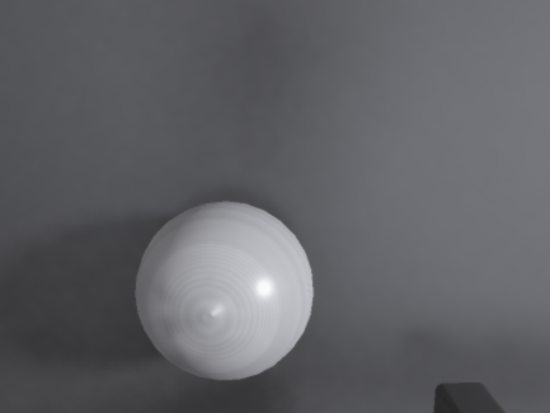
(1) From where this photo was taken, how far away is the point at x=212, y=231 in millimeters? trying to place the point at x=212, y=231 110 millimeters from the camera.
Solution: approximately 103 millimeters
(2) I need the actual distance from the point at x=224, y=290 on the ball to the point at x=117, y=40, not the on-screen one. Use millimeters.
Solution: approximately 74 millimeters
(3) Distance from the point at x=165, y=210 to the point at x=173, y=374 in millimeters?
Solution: approximately 46 millimeters
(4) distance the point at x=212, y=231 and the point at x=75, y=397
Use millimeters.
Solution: approximately 79 millimeters
